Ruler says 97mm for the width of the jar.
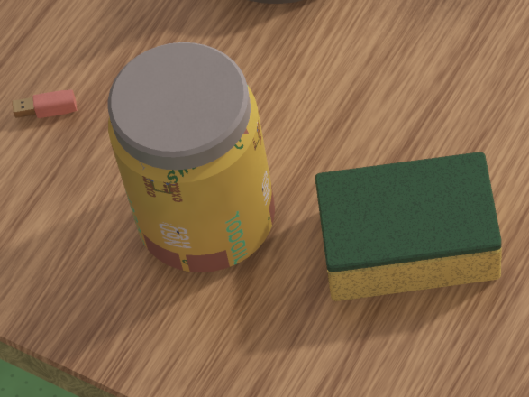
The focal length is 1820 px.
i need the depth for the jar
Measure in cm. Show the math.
Real size = 9.7 cm, as given
Opposite edges: (121, 174), (262, 139)
Size in the image = sqrt((262 - 121)**2 + (174 - 139)**2) = 145 px
Depth = focal length * real size / size in the image = 1820 * 9.7 / 145 = 121.8 cm
